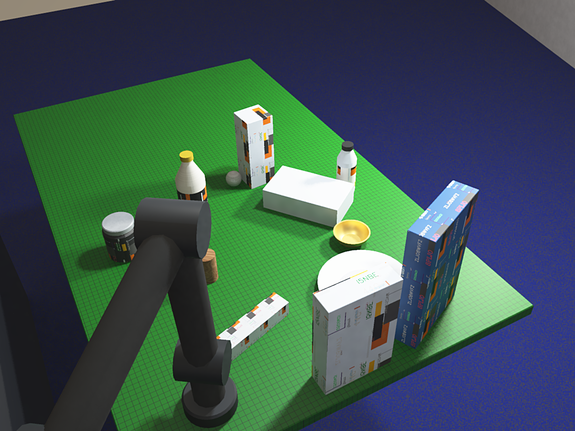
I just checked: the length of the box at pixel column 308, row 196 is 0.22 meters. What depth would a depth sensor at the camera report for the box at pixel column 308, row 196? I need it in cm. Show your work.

True size = 22.0 cm (as stated)
Endpoints: (267, 183), (349, 207)
Apparent size = sqrt((349 - 267)^2 + (207 - 183)^2) = 85 px
Focal length: about 580 px
Distance = focal length * true size / apparent size = 580 * 22.0 / 85 = 150.1 cm
